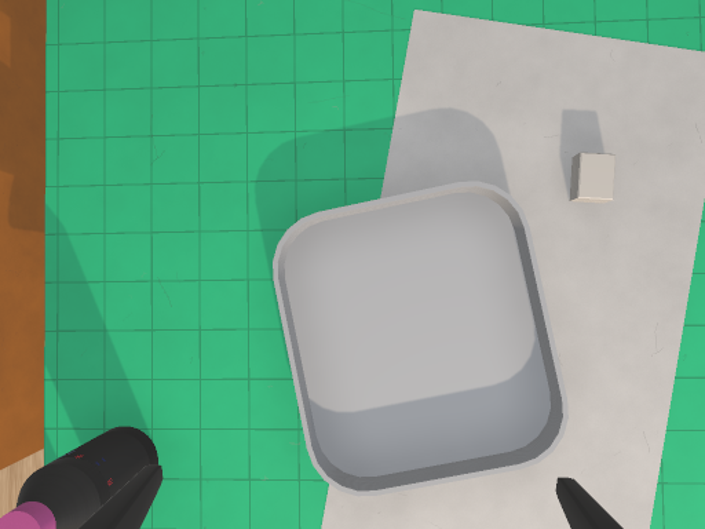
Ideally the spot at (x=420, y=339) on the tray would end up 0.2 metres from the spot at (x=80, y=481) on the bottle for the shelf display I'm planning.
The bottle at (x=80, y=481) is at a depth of 0.33 metres.
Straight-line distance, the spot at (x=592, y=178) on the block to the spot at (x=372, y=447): 0.27 metres.
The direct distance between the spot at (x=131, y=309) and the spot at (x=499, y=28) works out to 0.38 metres.
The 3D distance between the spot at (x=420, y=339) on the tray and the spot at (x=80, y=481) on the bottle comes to 0.26 metres.
